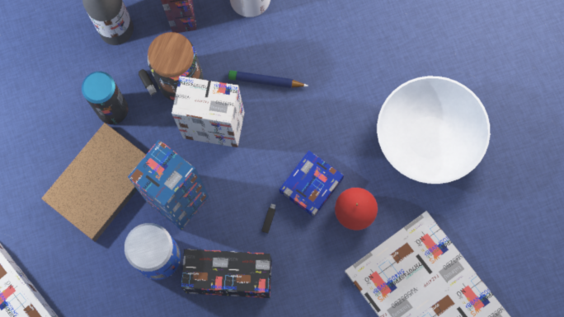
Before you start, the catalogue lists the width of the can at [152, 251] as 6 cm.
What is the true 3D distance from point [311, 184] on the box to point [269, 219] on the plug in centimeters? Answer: 8
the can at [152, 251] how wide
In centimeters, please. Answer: 6
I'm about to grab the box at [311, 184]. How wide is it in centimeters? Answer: 6
